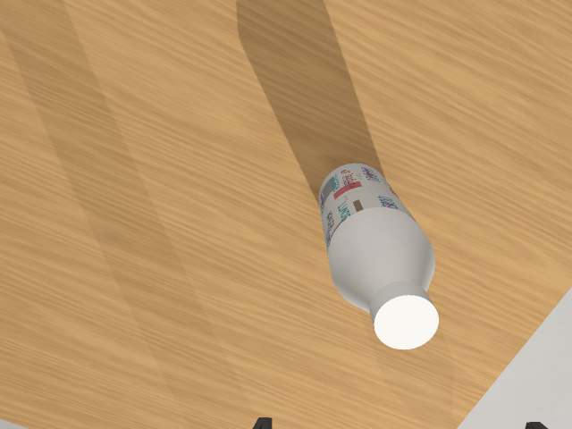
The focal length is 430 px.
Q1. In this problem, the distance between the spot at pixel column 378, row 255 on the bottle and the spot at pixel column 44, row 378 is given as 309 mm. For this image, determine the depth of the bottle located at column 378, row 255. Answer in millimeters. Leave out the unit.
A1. 173

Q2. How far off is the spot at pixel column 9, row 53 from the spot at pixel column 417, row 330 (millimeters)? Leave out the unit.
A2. 275

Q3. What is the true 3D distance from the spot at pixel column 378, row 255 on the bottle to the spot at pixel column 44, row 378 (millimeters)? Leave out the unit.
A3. 309

